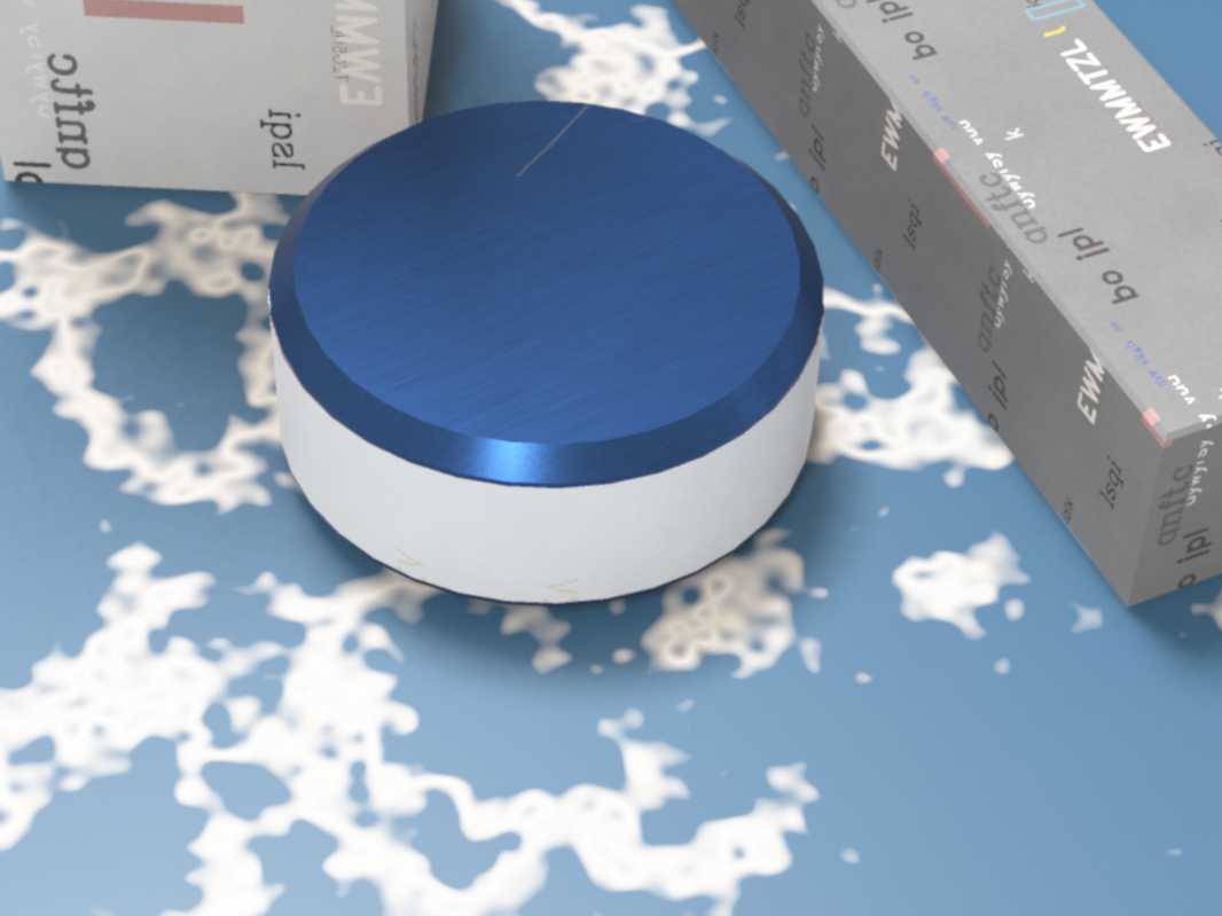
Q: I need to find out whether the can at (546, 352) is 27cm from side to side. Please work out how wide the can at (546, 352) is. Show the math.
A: Depth ≈ 44.2 cm
Endpoints: (273, 353), (820, 353)
Size in pixels = 820 - 273 = 547 px
Focal length ≈ 2950 px
Real size = depth * size in pixels / focal length = 44.2 * 547 / 2950 = 8.2 cm
